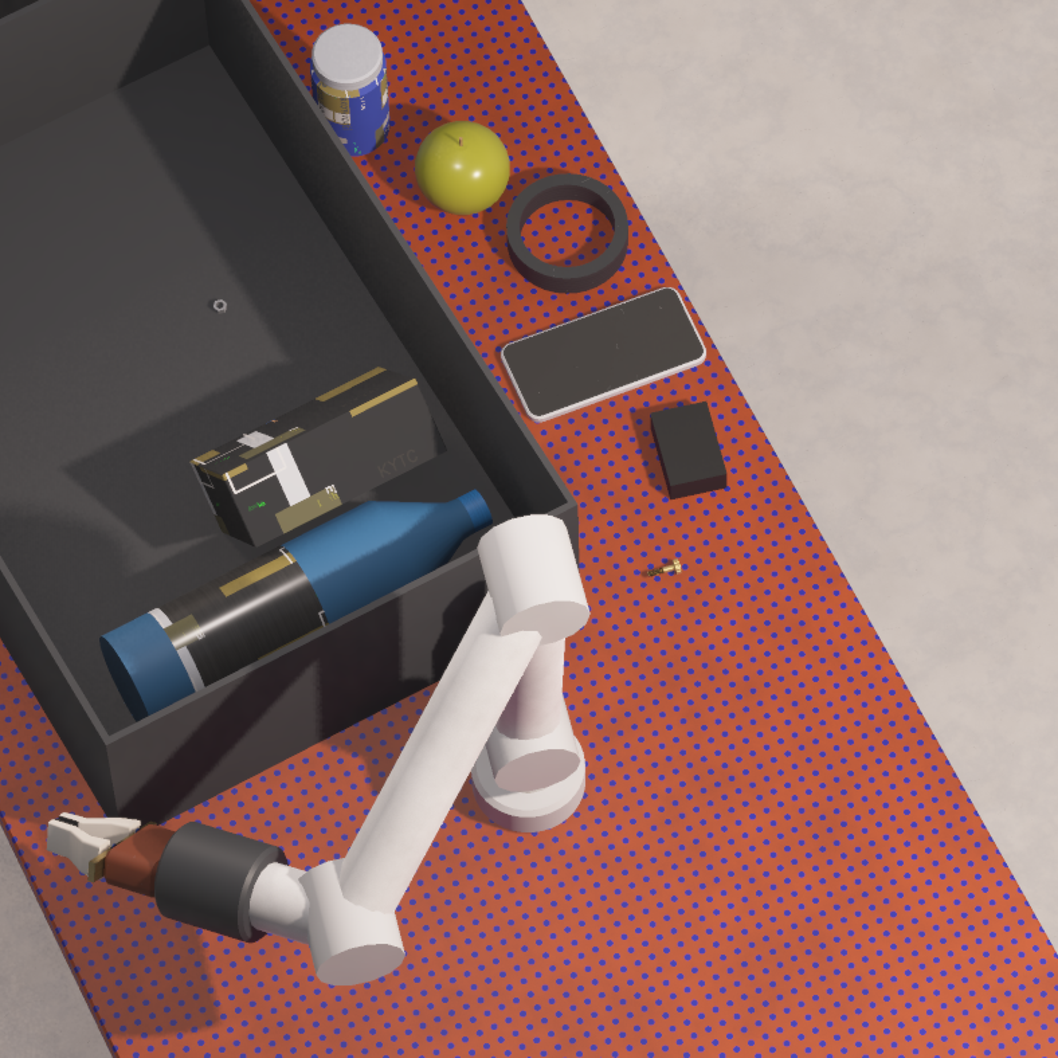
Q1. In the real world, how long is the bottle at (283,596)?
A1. ~0.32 metres

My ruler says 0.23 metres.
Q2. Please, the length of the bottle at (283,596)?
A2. 0.23 metres

